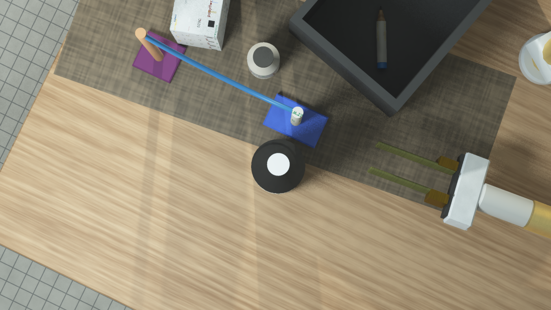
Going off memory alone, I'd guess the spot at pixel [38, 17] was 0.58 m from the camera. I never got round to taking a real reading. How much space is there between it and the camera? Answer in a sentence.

I'd estimate 3.64 m.

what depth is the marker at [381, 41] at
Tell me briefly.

Estimated at 2.67 m.

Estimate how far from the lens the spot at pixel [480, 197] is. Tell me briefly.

Maybe 2.58 m.

